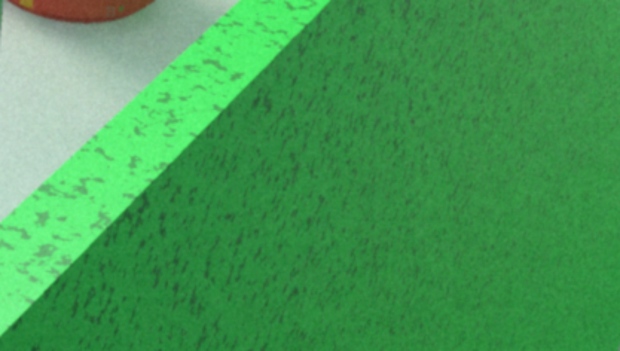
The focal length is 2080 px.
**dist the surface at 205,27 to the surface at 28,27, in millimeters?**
Approx. 77 millimetres.

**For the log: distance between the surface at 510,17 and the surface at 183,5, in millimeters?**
Approx. 155 millimetres.

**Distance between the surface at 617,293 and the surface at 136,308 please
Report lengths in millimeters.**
Approx. 1223 millimetres.

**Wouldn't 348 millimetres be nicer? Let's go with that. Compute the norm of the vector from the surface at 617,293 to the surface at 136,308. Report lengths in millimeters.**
Approx. 1223 millimetres.

